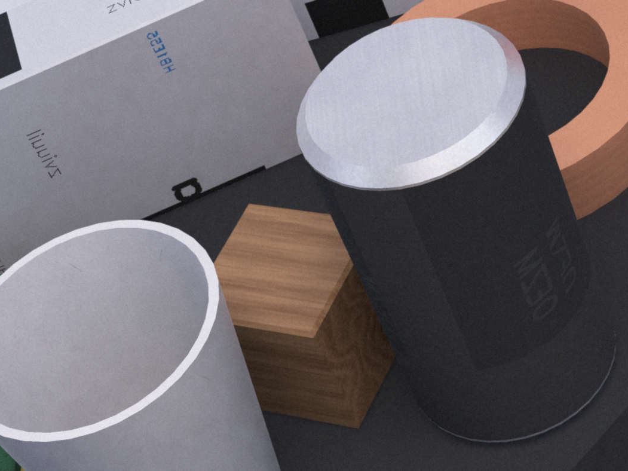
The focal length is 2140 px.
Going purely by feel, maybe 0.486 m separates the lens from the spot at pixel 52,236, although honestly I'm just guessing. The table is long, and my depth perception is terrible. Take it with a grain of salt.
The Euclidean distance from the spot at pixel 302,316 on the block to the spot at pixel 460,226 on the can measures 0.084 m.
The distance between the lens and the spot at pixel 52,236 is 0.765 m.
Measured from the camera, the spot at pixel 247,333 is 0.657 m away.
